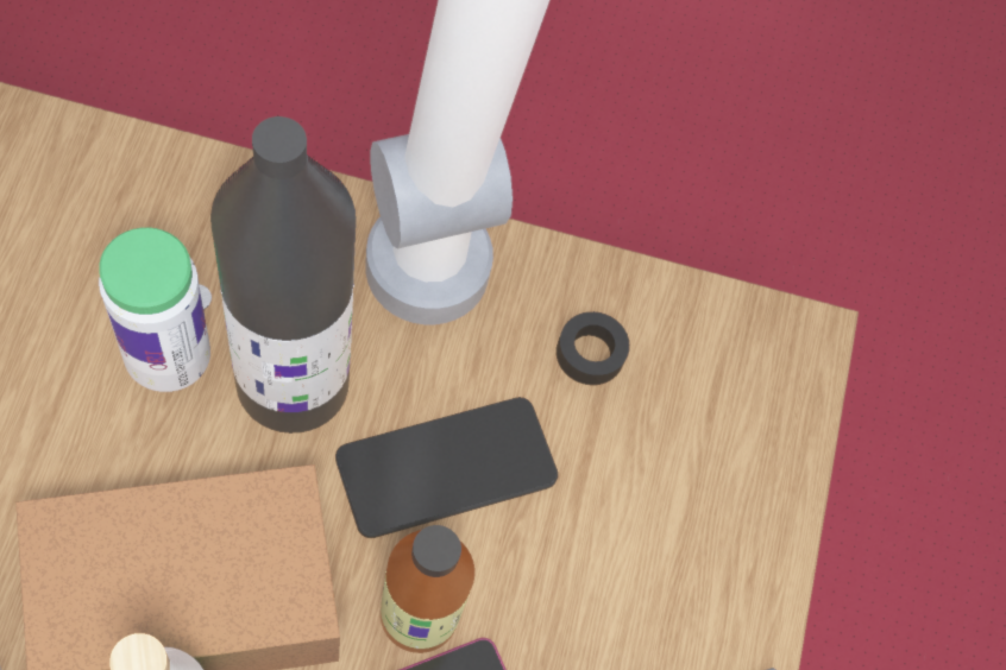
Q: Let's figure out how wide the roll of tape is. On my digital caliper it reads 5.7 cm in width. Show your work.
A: Actual size = 5.7 cm (your figure)
So the width is 5.7 cm.
